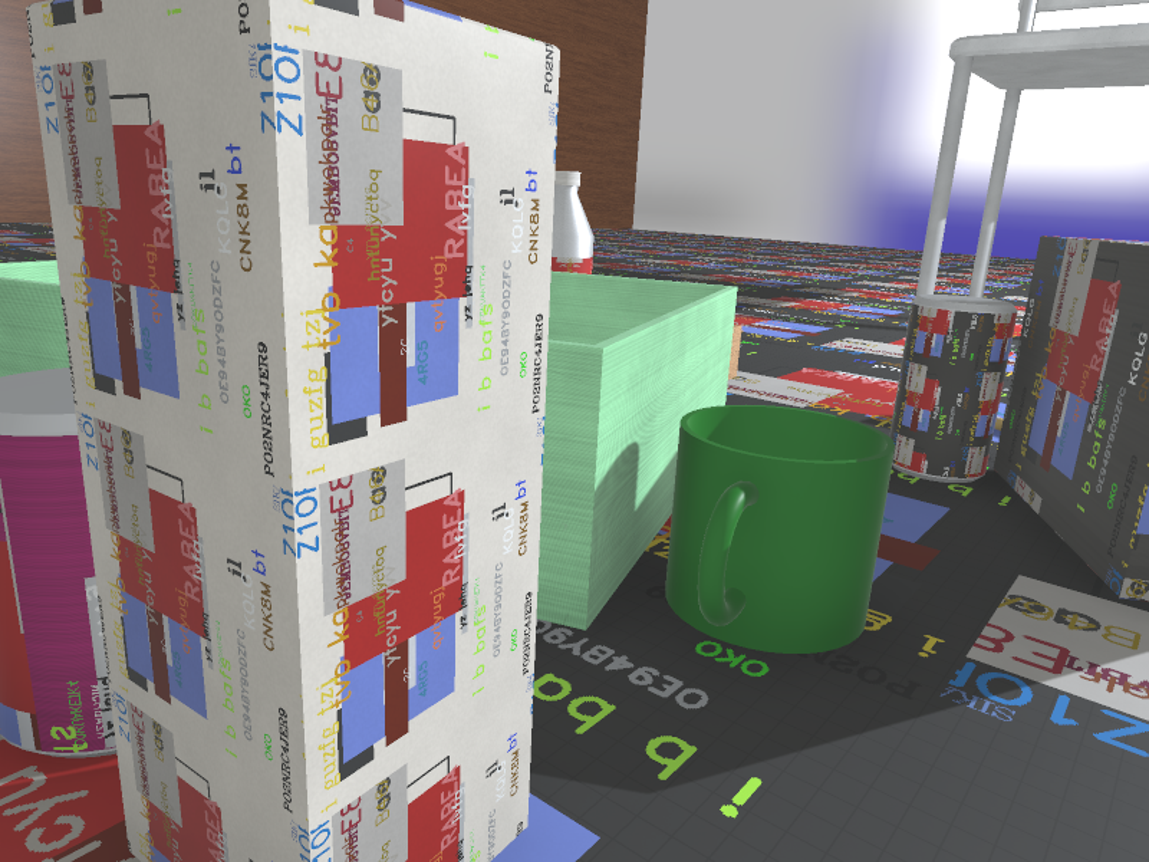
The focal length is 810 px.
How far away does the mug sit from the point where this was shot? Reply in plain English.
Maybe 316 mm.
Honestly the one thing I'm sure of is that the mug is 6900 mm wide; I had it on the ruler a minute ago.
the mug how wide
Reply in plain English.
Roughly 85 mm. The 6900 mm figure must have the wrong number or unit.
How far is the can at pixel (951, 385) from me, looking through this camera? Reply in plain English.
It's roughly 536 mm from the lens.
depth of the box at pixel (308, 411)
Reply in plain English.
It's roughly 140 mm from the lens.
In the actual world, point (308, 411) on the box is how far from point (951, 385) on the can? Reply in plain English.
About 495 mm apart.
